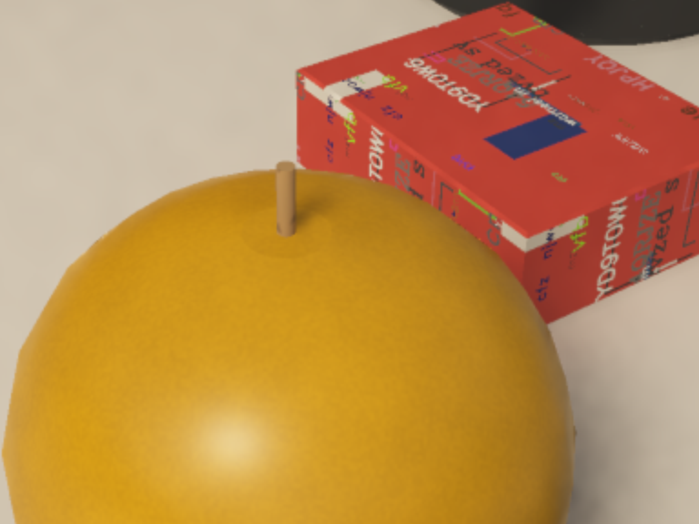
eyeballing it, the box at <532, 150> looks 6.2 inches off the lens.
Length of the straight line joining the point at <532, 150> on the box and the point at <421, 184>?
1 inch
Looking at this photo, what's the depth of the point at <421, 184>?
11.1 inches
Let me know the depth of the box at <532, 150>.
11.1 inches
